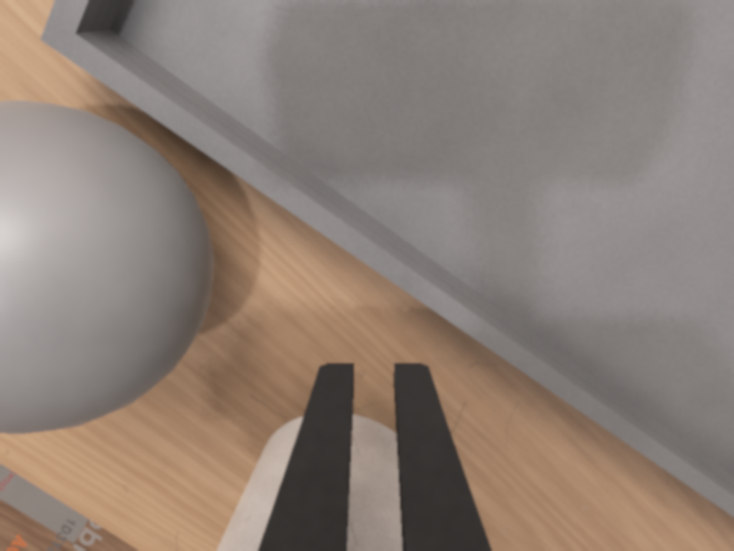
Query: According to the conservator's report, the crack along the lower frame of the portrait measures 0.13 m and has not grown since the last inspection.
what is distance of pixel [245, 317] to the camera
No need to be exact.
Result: 0.13 m.
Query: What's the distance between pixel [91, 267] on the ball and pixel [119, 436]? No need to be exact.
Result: 0.1 m.
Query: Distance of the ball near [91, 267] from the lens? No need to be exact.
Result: 0.07 m.
